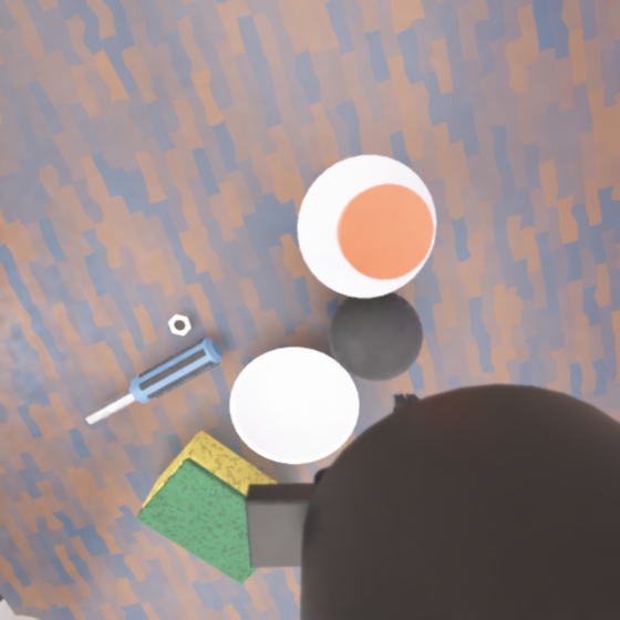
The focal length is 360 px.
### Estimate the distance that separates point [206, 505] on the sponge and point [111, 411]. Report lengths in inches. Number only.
3.6

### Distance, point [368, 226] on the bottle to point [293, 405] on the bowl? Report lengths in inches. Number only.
6.9

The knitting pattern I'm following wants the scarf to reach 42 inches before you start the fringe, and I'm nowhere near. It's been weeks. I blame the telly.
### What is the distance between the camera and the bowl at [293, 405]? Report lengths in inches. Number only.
10.1

